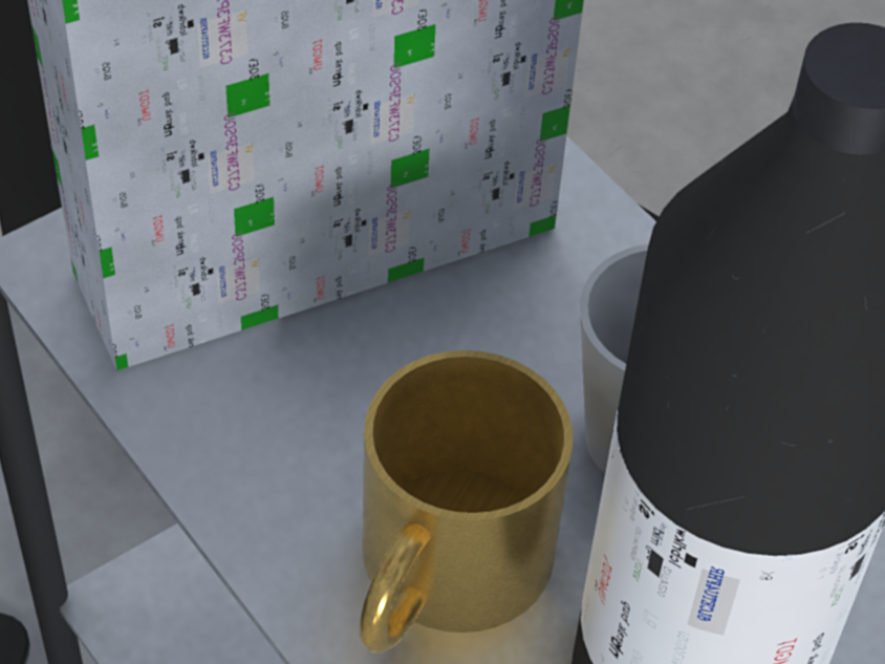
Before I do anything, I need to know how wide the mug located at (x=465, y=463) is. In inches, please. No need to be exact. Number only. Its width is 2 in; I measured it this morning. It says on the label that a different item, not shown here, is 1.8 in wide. 2
